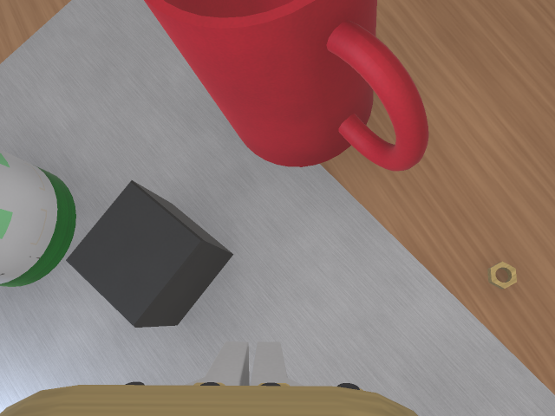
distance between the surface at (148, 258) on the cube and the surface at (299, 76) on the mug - 9 centimeters.
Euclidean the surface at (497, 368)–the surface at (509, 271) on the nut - 3.9 centimeters.
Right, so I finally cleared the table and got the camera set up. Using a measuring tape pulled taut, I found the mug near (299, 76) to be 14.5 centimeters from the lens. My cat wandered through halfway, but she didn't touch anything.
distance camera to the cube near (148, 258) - 18.4 centimeters.
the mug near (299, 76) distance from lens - 14.5 centimeters.
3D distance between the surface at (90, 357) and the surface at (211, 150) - 12.2 centimeters.
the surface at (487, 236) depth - 20.4 centimeters.
